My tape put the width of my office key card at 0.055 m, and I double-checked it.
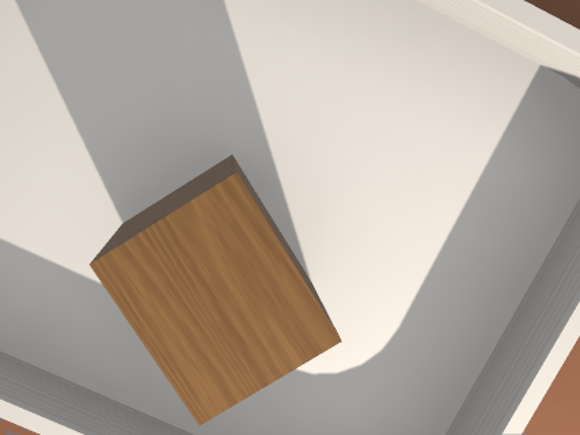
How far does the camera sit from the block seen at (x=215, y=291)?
Somewhere near 0.207 m.
